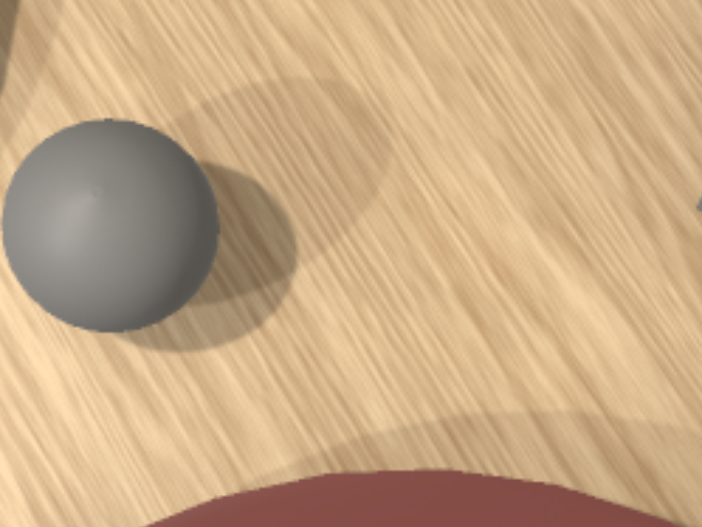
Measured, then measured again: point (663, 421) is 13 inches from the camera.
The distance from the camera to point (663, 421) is 13 inches.
